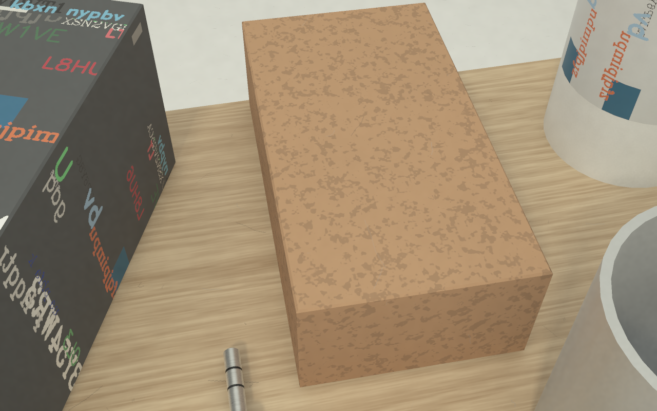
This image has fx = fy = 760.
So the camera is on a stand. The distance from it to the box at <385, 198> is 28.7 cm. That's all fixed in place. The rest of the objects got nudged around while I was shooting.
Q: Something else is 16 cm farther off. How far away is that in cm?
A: 44.7
